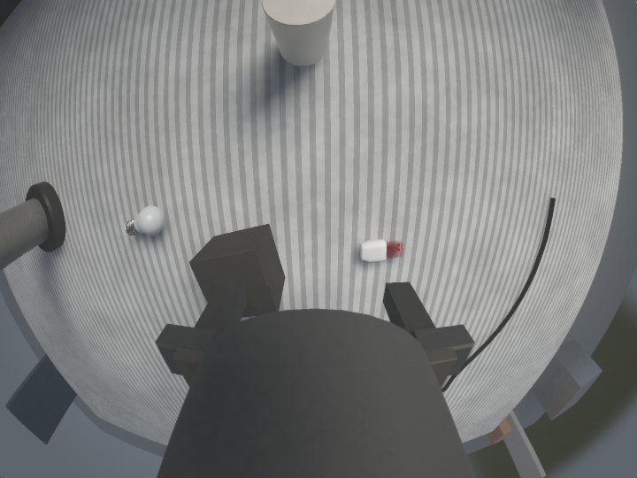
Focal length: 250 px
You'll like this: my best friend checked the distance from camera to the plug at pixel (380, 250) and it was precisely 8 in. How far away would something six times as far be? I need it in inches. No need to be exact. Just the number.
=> 48
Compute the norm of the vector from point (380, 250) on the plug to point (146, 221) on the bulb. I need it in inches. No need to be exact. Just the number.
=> 8
